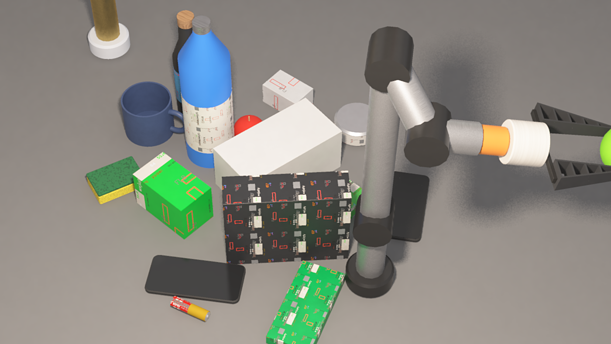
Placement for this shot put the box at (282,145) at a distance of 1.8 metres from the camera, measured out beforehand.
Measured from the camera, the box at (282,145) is 1.8 metres away.
